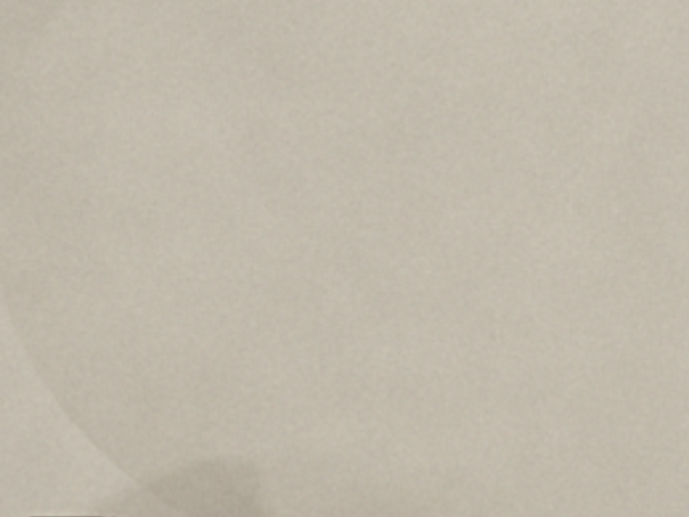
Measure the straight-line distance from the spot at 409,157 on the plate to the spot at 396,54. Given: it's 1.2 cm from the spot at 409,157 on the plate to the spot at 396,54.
1.2 cm
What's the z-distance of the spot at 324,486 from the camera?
12.8 cm
